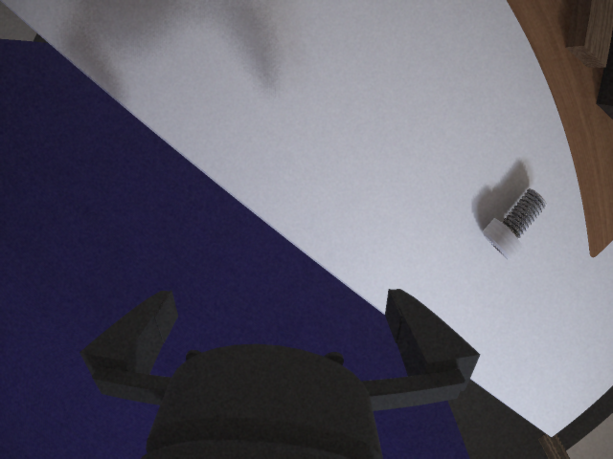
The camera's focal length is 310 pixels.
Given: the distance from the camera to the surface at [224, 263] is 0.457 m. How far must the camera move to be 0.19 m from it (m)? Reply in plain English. That would be 0.267 m.
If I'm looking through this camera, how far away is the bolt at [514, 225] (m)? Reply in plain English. 0.18 m.
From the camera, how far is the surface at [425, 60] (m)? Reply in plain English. The depth is 0.16 m.
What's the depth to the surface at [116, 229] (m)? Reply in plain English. Depth: 0.332 m.
